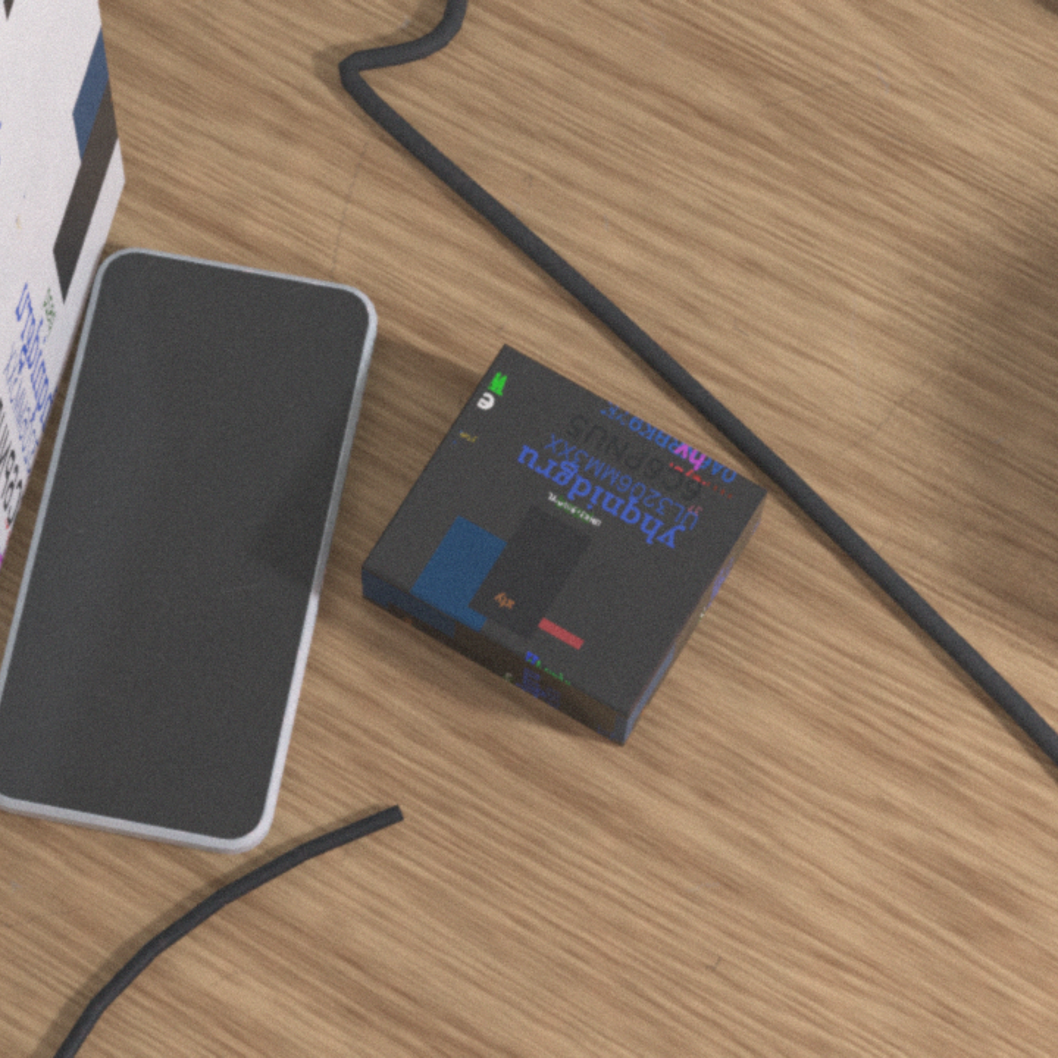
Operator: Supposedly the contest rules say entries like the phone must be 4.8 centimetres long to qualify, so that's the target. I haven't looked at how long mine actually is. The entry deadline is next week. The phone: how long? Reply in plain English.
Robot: It comes to about 15.4 centimetres.
